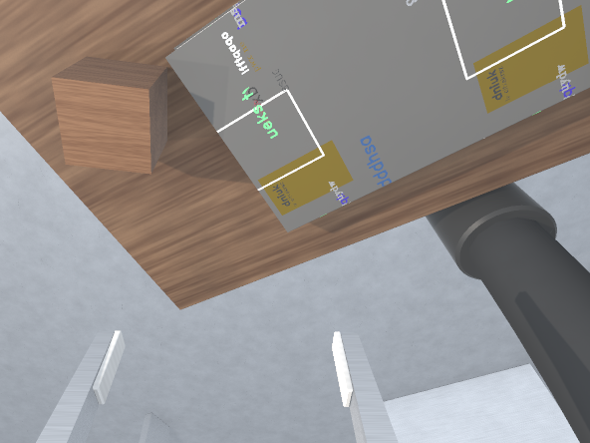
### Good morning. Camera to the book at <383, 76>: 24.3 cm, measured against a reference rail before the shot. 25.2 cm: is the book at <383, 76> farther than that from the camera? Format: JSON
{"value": false}

